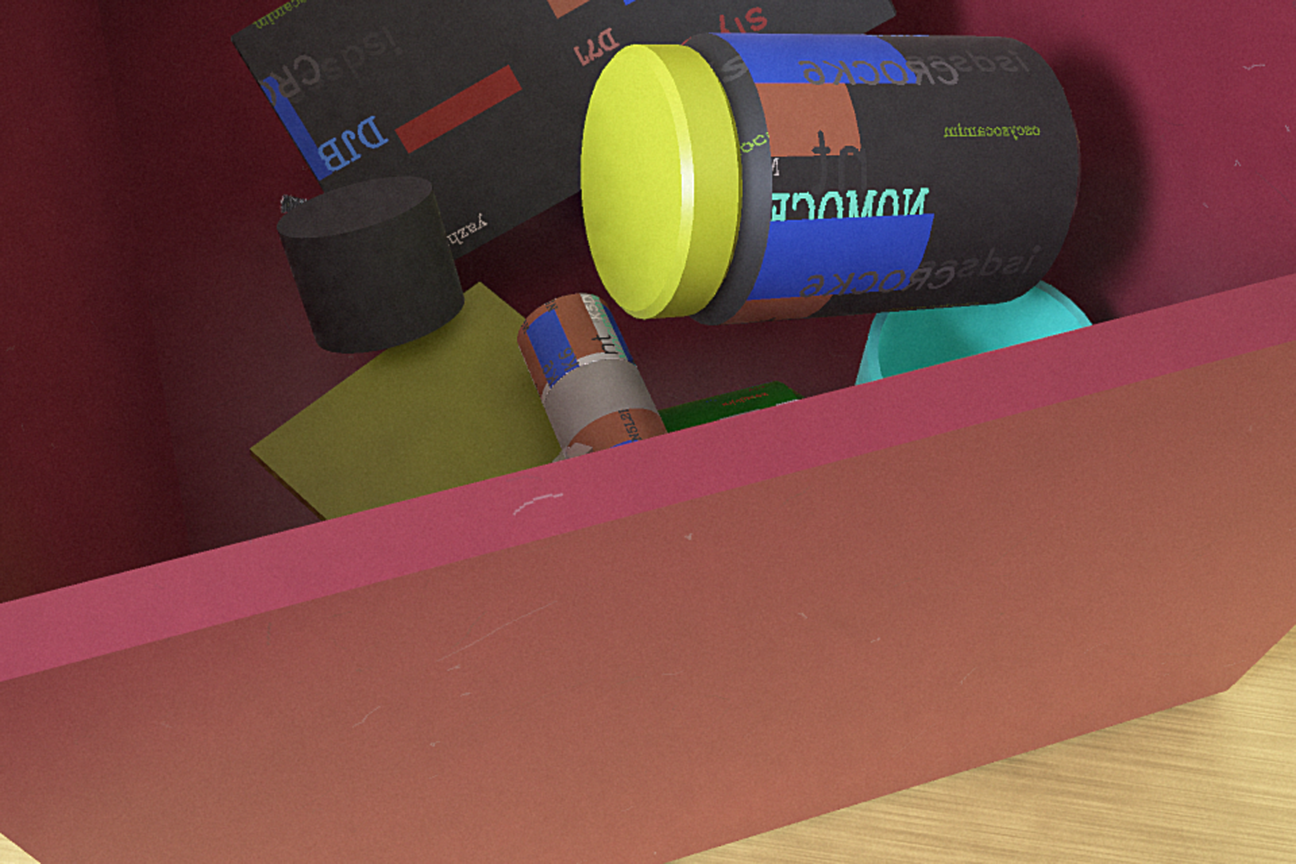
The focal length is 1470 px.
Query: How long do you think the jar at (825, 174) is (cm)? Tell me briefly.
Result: Approximately 12.3 cm.
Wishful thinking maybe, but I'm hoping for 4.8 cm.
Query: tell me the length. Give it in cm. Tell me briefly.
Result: 12.3 cm.
